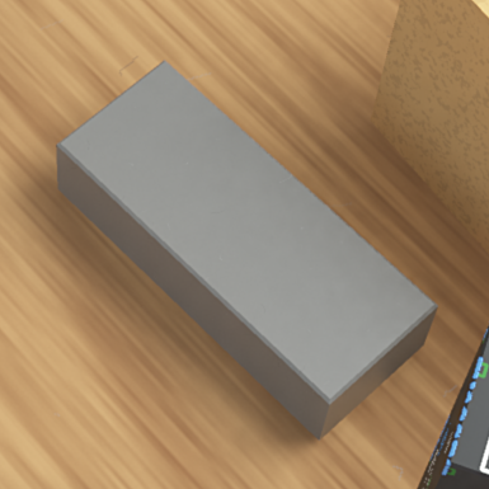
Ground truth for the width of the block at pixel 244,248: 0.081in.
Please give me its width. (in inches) That 0.081in doesn't fit this picture. I'd estimate 2.5in.
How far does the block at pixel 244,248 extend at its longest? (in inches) Approximately 5.7in
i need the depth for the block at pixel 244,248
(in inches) Approximately 26.6in
